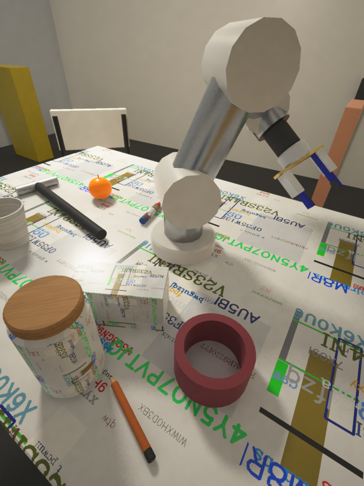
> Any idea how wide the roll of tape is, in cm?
~9.6 cm.
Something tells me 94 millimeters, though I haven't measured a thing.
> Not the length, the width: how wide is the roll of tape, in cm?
~9.6 cm.
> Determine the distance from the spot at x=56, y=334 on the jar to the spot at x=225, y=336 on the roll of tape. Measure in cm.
~21.7 cm.
